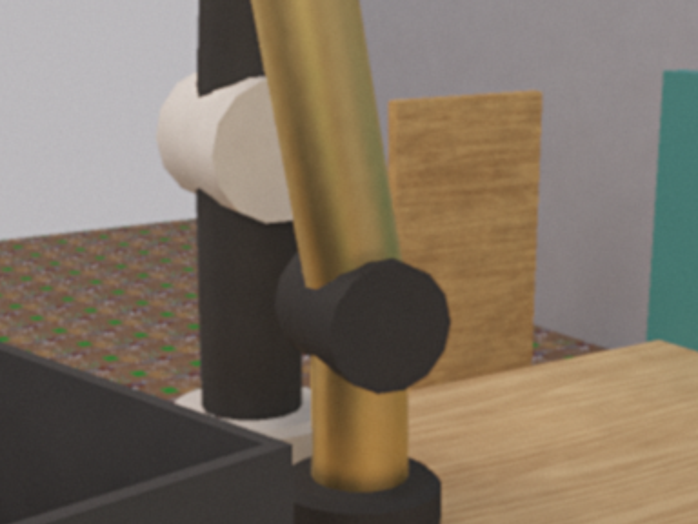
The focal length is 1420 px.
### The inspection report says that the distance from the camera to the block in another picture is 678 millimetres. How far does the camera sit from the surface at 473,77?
4193 millimetres

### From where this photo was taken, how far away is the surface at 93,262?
4882 millimetres

